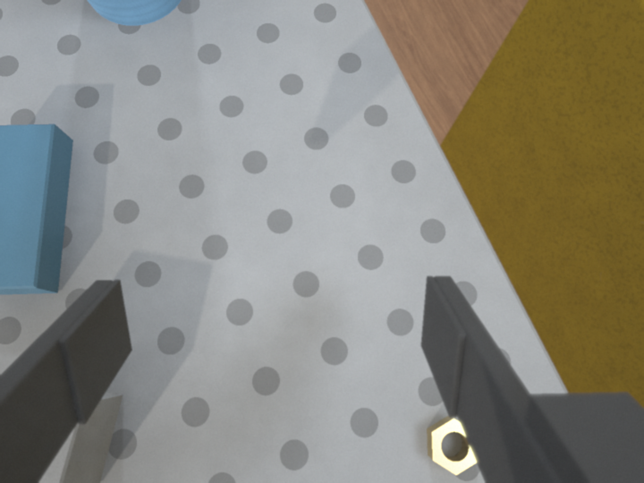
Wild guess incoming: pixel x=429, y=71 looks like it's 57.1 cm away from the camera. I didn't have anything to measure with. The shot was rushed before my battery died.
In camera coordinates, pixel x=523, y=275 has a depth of 87.2 cm.
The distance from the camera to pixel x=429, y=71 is 124.5 cm.
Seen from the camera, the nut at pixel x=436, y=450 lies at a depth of 16.4 cm.
